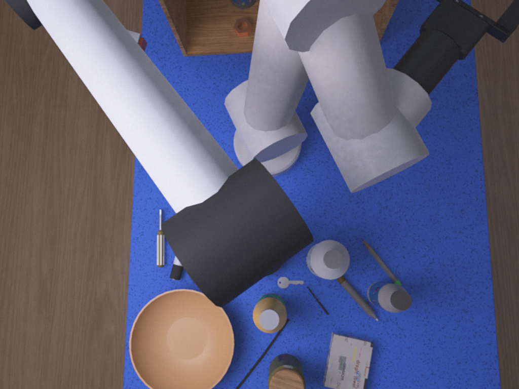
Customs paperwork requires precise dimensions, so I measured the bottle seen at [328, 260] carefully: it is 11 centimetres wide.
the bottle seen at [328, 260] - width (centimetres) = 11
